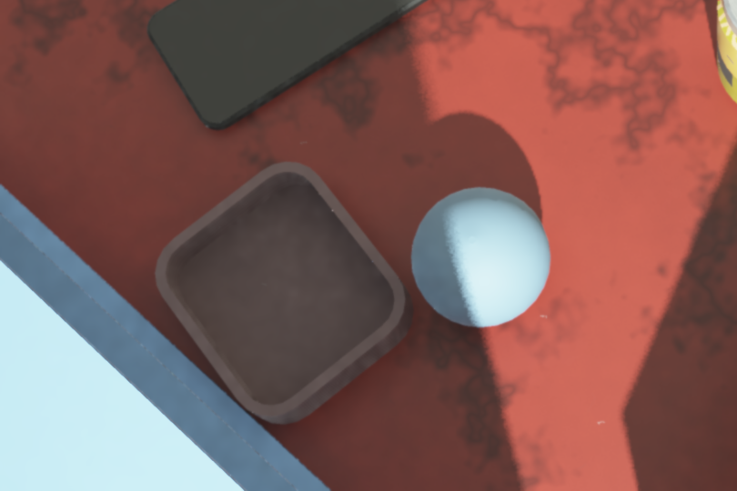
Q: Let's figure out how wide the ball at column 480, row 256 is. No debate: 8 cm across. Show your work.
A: True size ≈ 8.0 cm (from the question)
So the width is 8.0 cm.
